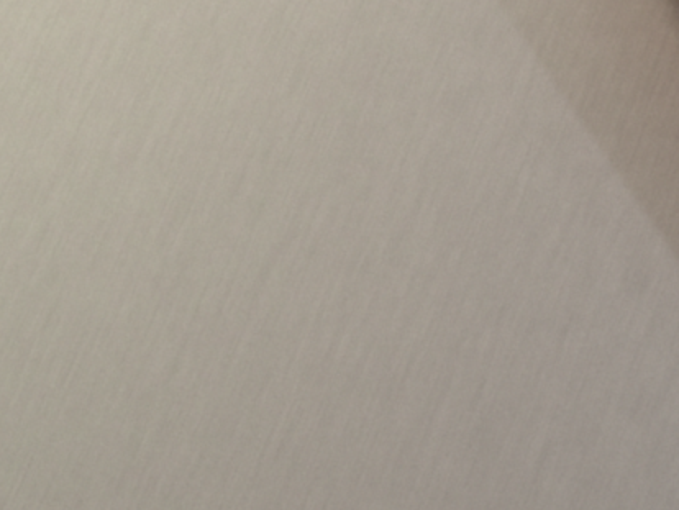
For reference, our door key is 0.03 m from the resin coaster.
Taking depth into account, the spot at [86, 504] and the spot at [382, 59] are 0.2 m apart.
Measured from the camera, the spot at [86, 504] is 1.43 m away.
